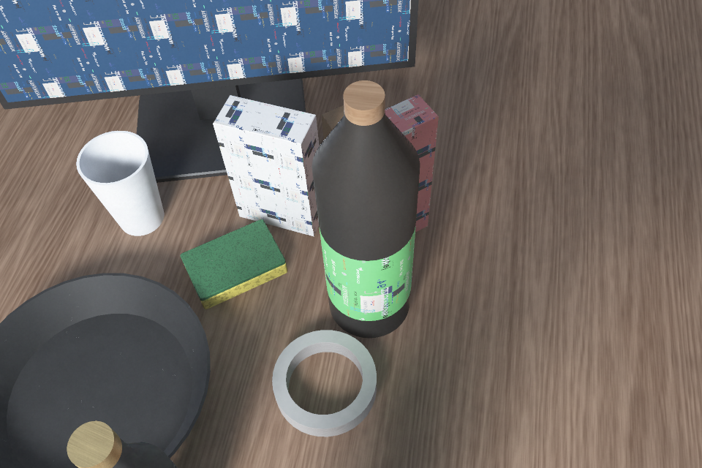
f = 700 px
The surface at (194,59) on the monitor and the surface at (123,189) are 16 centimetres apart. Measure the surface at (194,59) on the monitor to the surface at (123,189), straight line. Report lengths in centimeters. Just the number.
16
